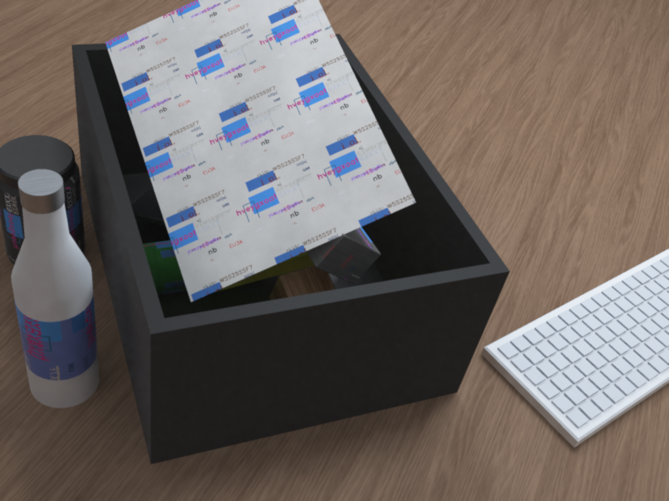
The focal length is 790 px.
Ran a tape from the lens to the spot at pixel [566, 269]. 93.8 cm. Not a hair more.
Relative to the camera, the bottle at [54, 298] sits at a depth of 60 cm.
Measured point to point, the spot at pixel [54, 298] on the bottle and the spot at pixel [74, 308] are 2.1 cm apart.
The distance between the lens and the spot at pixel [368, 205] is 67.2 cm.
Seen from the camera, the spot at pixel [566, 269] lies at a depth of 93.8 cm.
